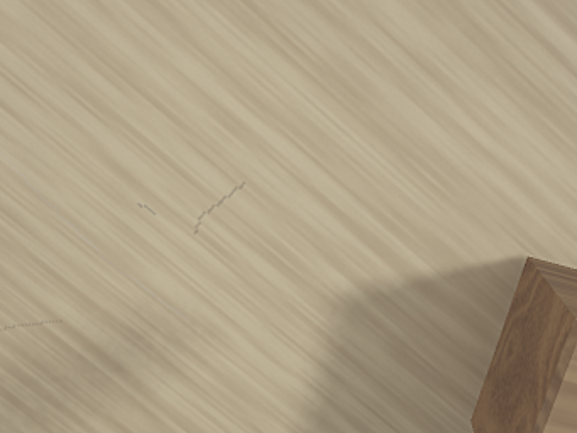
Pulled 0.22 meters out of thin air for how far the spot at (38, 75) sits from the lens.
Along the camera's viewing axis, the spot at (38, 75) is 0.17 meters out.
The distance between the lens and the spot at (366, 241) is 0.167 meters.
